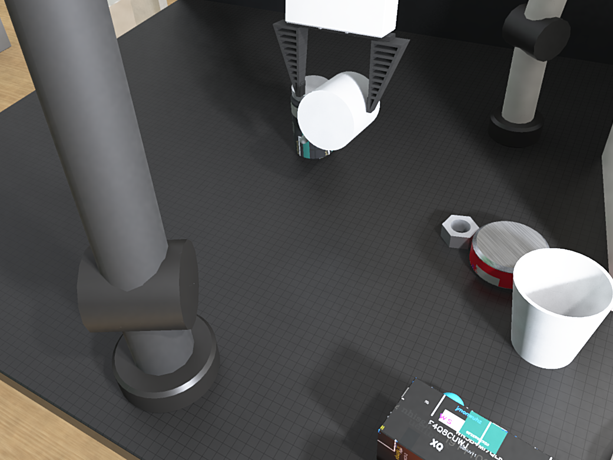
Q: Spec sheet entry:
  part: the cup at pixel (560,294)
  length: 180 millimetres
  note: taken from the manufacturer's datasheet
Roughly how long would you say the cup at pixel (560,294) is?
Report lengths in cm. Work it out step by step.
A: True size ~ 18.0 cm, as given
There's nothing to calculate: the length is 18.0 cm.
